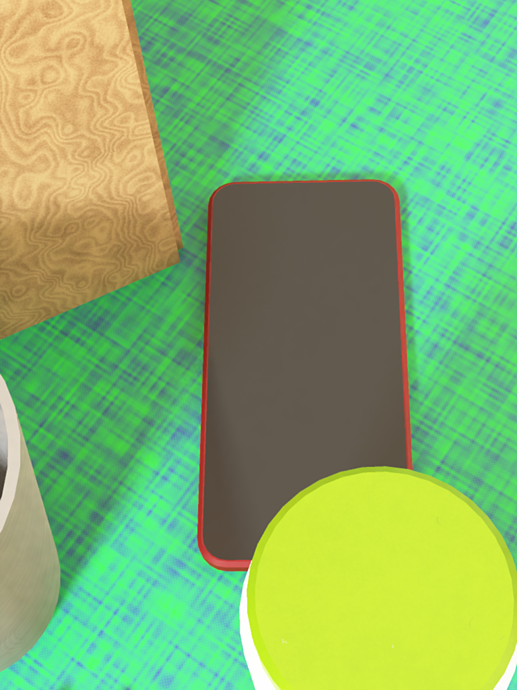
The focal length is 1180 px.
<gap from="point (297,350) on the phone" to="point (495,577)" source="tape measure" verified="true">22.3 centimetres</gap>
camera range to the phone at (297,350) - 55.2 centimetres
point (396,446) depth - 52.9 centimetres
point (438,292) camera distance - 57.4 centimetres
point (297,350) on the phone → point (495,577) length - 22.3 centimetres
